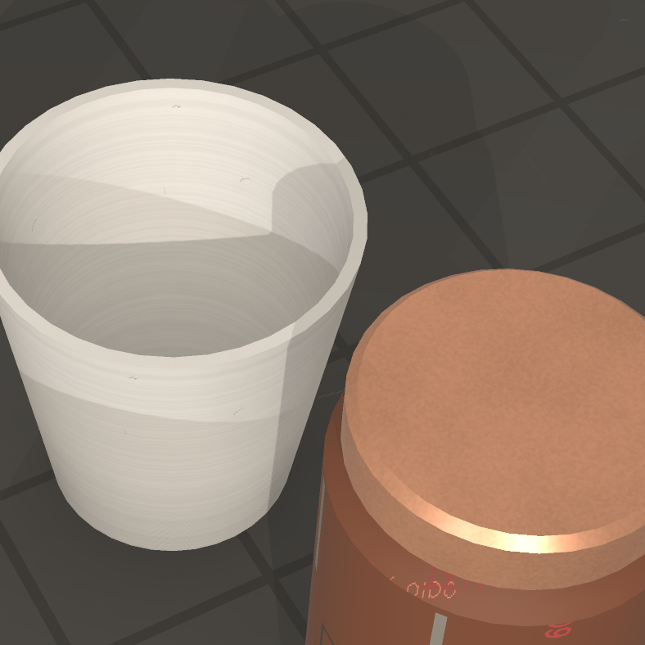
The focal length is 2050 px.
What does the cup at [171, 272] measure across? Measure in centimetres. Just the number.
7.9
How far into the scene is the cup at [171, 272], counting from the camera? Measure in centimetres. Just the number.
50.1
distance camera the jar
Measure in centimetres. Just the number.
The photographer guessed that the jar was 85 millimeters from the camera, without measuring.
33.7
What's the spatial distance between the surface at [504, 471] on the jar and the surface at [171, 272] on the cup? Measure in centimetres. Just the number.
17.9
